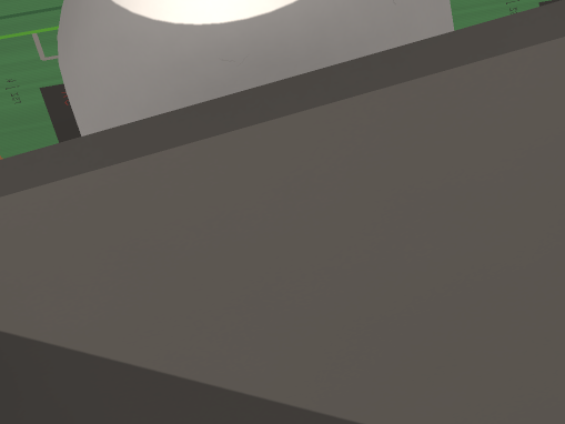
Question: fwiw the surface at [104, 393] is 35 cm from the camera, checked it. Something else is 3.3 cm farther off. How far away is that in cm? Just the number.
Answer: 38.3

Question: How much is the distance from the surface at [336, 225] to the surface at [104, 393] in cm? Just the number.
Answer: 3.6

